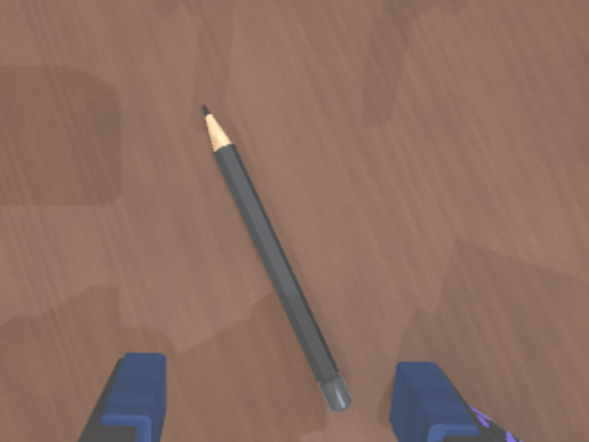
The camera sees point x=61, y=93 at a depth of 16 centimetres.
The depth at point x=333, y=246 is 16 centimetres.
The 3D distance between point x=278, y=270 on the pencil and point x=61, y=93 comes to 8 centimetres.
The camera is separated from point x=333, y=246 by 16 centimetres.
